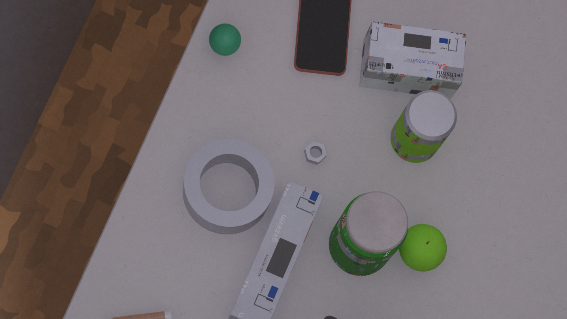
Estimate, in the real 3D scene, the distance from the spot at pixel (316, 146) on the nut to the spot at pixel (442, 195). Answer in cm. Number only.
18

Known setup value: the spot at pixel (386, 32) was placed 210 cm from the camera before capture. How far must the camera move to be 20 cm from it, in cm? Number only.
190

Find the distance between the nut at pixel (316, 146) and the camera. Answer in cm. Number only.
212

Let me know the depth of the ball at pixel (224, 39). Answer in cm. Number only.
211

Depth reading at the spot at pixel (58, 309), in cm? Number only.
285

